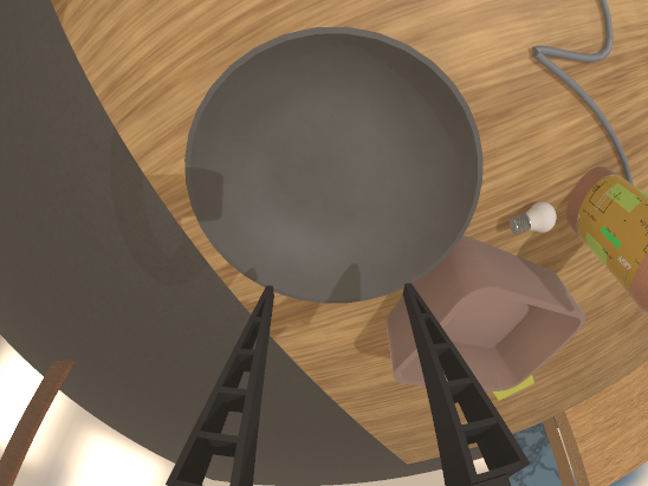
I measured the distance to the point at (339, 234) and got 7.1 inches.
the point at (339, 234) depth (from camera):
7.1 inches
